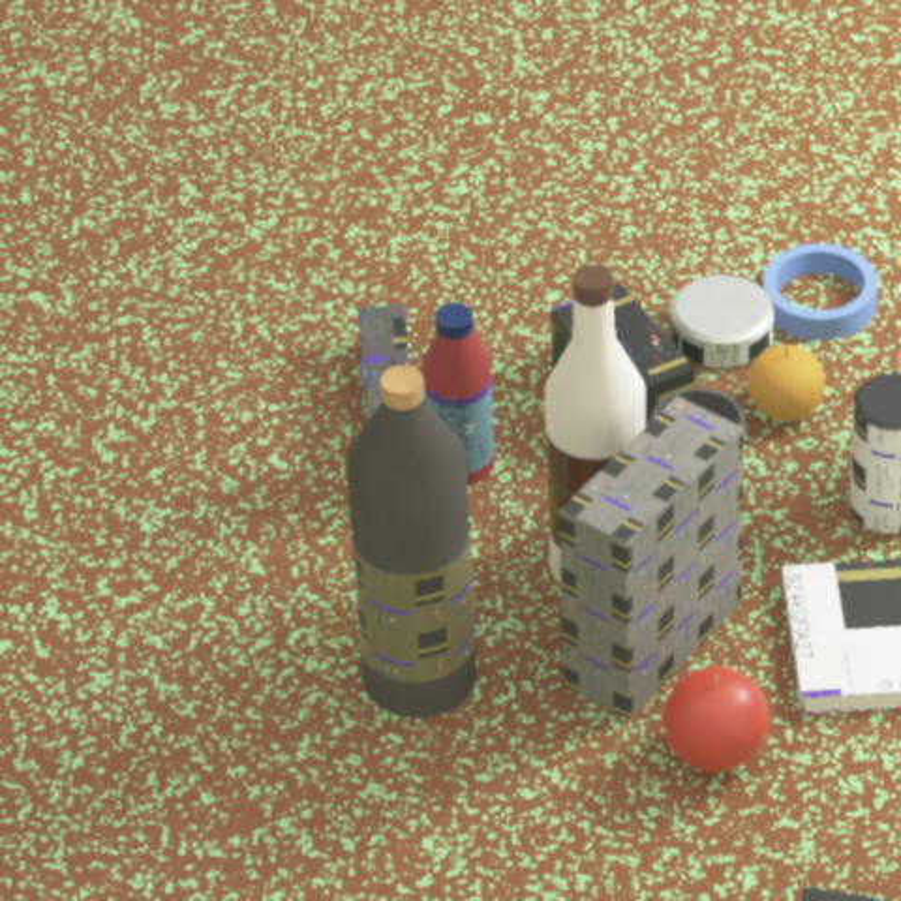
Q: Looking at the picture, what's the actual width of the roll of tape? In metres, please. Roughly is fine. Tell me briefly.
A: The width of the roll of tape is 0.1 meters.
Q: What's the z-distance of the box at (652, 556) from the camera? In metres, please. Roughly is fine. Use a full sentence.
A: Measured from the camera, the box at (652, 556) is 3.2 meters away.
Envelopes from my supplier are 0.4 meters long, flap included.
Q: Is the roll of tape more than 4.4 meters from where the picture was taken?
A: no
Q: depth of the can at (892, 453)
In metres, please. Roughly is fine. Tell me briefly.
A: The scene depth at the can at (892, 453) is 3.4 meters.
